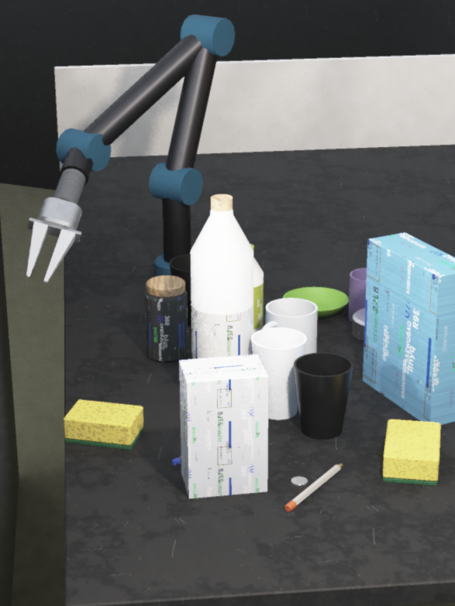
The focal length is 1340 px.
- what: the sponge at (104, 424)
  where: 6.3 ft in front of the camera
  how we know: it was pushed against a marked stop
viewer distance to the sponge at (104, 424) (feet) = 6.3
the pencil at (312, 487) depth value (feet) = 5.9
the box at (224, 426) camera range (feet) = 5.8
